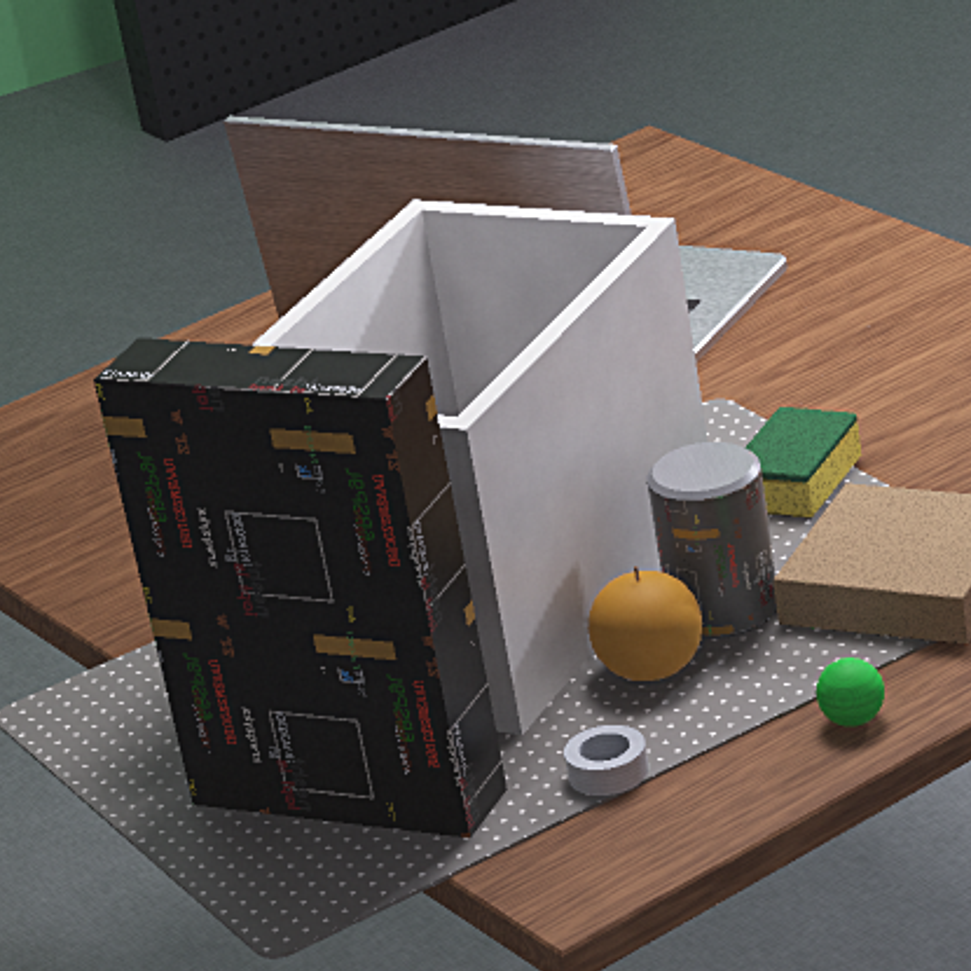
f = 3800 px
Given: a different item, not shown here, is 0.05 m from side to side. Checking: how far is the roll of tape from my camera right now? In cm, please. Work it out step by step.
True size ≈ 5.1 cm
Edge pixels: (565, 760), (646, 760)
Size in the image = 646 - 565 = 81 px
Distance from the camera = focal length * true size / size in the image = 3800 * 5.1 / 81 = 239.3 cm
